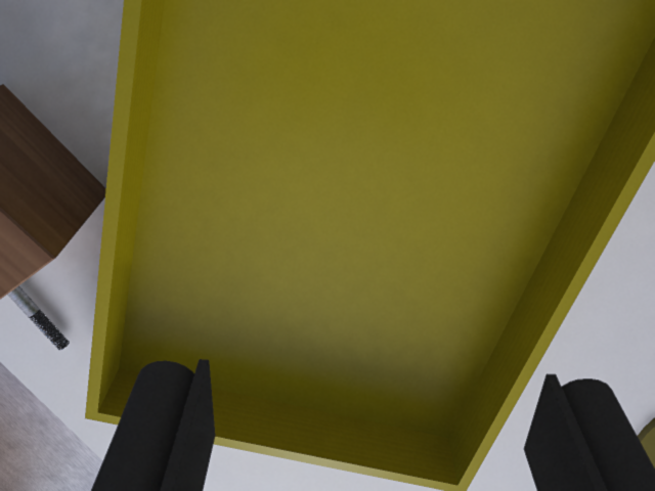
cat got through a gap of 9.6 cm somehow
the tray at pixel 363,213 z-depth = 23.6 cm.
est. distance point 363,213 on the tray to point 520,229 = 6.2 cm.
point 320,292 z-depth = 25.4 cm.
